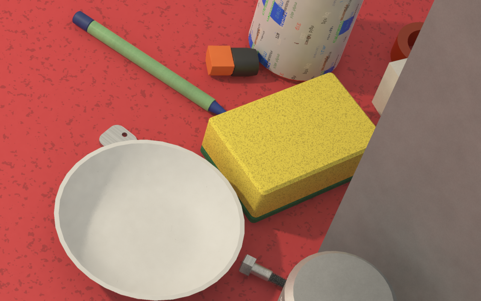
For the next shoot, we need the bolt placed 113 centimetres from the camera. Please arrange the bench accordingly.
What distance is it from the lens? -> around 81.7 centimetres
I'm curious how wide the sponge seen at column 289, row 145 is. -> around 7.9 centimetres
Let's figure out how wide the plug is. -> around 2.1 centimetres
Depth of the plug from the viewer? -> around 91.6 centimetres
